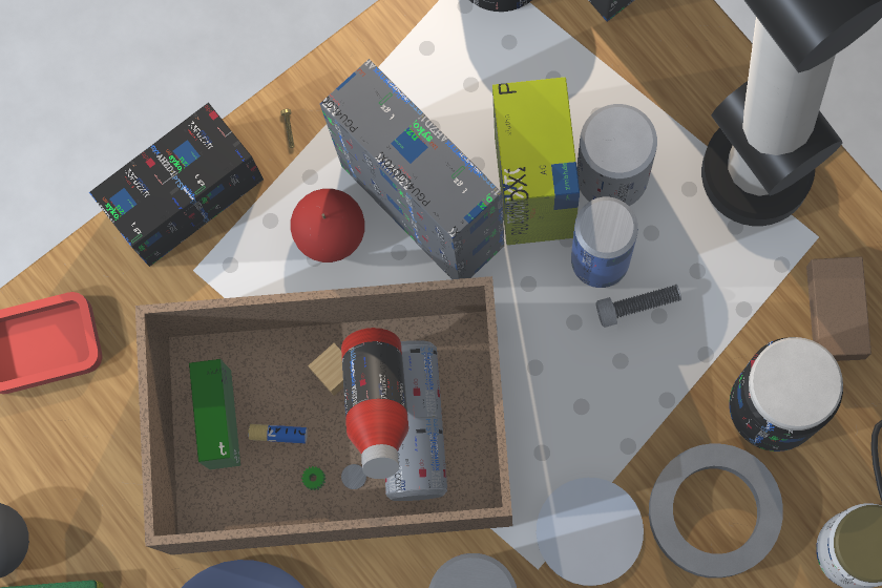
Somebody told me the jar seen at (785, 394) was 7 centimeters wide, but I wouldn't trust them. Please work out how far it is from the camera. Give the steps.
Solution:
Actual size ≈ 8.0 cm
Endpoints: (750, 359), (820, 428)
Apparent size = √((820 - 750)² + (428 - 359)²) = 98 px
Focal length ≈ 1940 px
Distance = focal length × actual size / apparent size = 1940 × 8.0 / 98 = 158.4 cm
